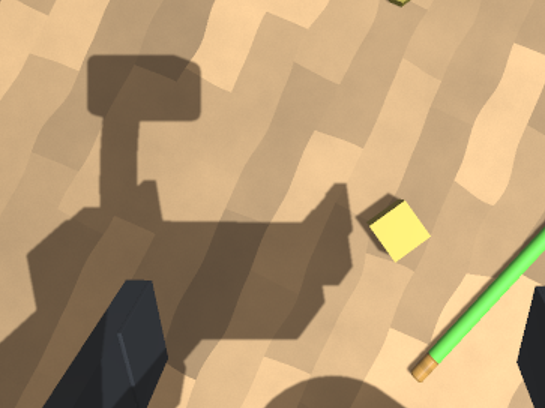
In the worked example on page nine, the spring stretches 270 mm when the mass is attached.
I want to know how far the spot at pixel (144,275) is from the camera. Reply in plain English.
The distance between the lens and the spot at pixel (144,275) is 263 mm.
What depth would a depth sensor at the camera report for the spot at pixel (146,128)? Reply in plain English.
Along the camera's viewing axis, the spot at pixel (146,128) is 258 mm out.
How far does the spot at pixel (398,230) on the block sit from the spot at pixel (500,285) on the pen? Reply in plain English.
From the spot at pixel (500,285) on the pen to the spot at pixel (398,230) on the block it is 65 mm.
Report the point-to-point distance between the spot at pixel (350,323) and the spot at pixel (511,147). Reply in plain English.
The 3D distance between the spot at pixel (350,323) and the spot at pixel (511,147) comes to 128 mm.
